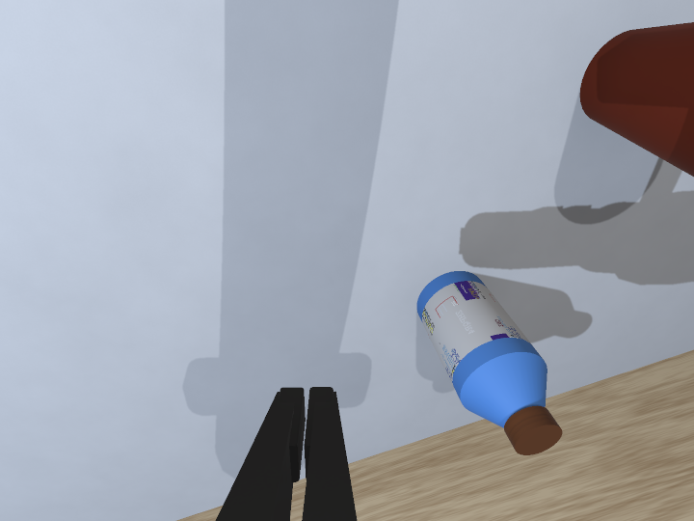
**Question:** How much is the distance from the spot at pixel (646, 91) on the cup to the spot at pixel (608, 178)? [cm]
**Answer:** ~11.1cm.

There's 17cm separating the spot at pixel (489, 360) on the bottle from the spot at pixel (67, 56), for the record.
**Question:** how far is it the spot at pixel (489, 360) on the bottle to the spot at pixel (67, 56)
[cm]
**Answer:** 17cm.

